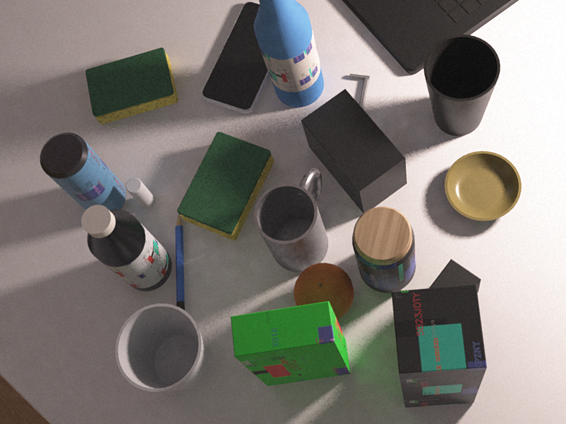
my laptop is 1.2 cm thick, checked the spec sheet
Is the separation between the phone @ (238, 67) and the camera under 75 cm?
nope
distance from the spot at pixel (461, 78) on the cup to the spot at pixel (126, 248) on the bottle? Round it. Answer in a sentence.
The segment joining the spot at pixel (461, 78) on the cup and the spot at pixel (126, 248) on the bottle has a length of 42 cm.
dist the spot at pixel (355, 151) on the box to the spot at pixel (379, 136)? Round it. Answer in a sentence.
The distance from the spot at pixel (355, 151) on the box to the spot at pixel (379, 136) is 3 cm.
